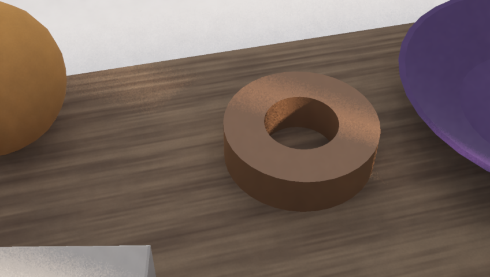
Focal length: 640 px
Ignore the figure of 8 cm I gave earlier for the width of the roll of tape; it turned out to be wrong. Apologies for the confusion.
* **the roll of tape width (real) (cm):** 6
